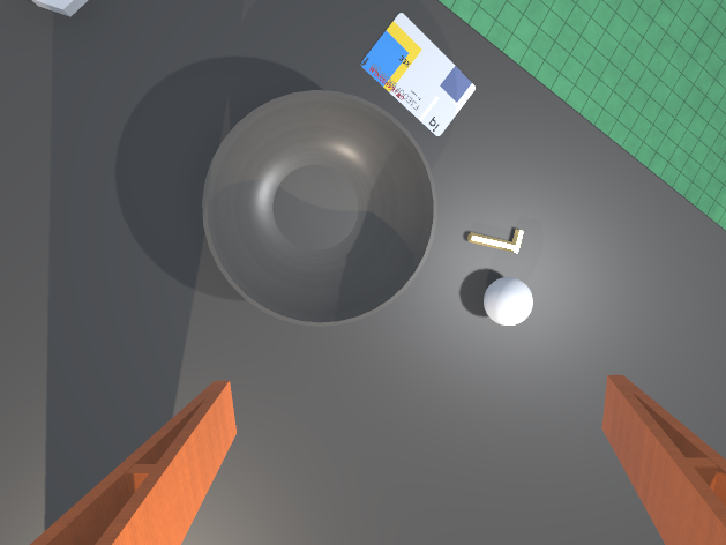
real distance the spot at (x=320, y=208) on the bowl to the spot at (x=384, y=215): 5.2 cm
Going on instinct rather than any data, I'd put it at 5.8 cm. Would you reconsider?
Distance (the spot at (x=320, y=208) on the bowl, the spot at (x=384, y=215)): 5.2 cm
